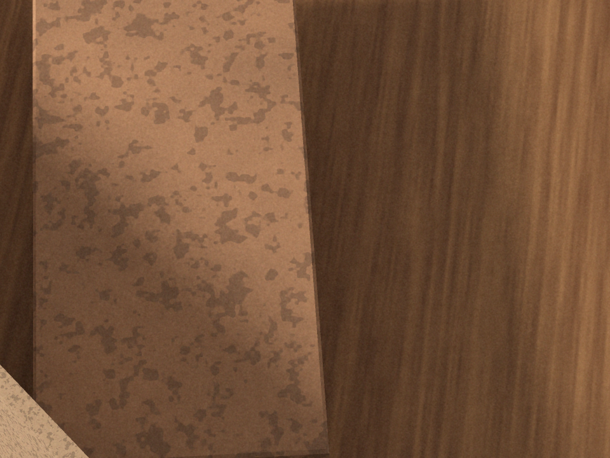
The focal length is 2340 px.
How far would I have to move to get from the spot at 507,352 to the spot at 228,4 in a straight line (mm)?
Roughly 113 mm in a straight line.
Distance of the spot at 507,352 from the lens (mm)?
Roughly 577 mm from the viewpoint.
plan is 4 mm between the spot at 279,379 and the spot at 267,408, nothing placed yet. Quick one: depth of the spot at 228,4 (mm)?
Maybe 596 mm.
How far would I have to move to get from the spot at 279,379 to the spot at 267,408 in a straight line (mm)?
Roughly 8 mm in a straight line.
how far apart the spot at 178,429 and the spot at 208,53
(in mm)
I'd say 105 mm.
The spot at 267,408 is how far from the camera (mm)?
Somewhere near 535 mm.
